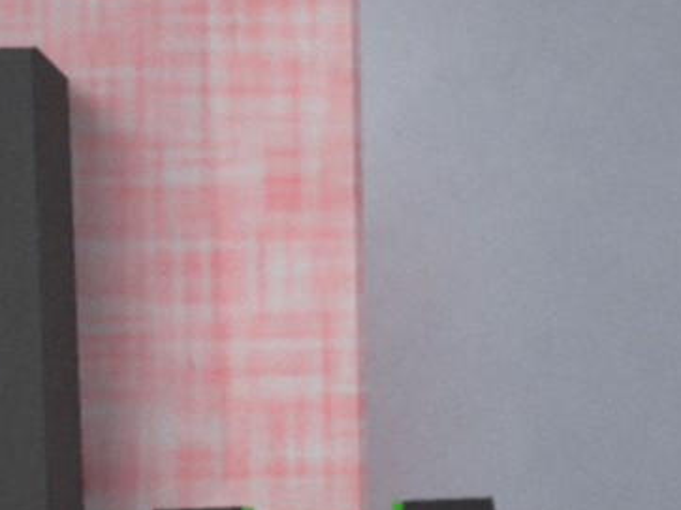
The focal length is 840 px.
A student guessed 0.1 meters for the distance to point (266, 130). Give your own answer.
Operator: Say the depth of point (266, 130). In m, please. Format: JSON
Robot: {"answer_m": 0.185}
